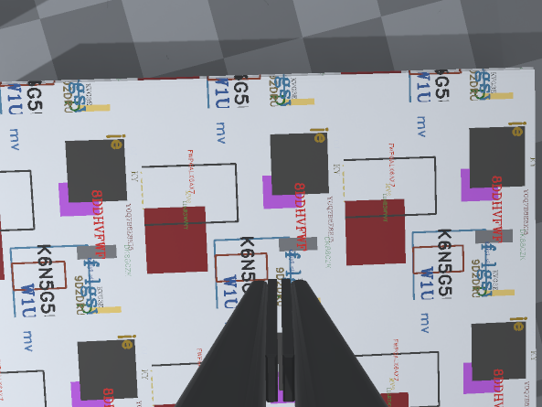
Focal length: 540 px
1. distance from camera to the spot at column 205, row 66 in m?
0.228 m, roughly.
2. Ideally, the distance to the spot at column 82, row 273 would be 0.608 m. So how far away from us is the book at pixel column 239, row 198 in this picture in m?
0.206 m or so.
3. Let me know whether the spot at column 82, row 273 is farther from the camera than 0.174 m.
Yes
